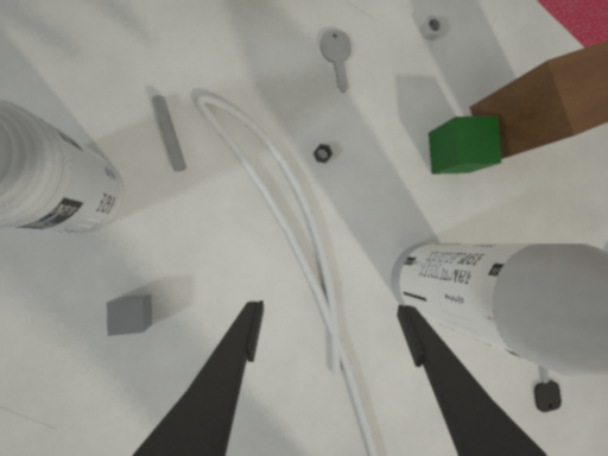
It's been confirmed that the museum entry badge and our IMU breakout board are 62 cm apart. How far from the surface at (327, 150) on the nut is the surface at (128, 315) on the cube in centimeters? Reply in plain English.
Looks like 18 cm.
